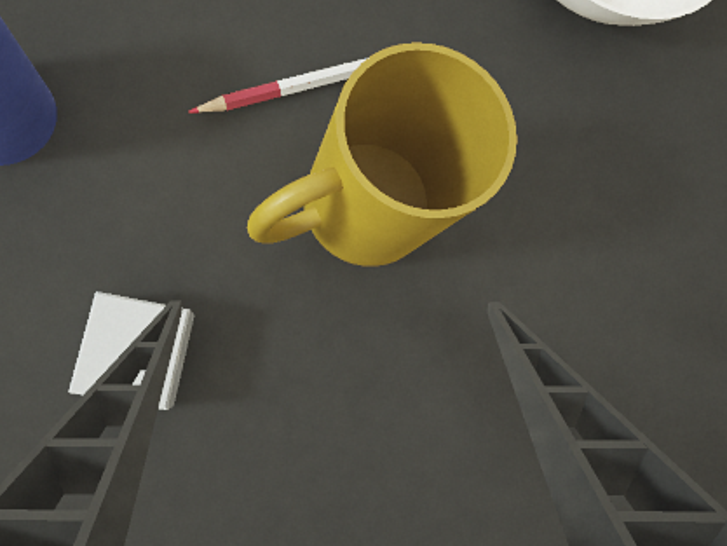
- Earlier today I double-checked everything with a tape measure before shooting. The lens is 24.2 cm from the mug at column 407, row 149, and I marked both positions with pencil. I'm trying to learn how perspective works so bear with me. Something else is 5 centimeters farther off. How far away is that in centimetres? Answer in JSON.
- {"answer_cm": 29.2}
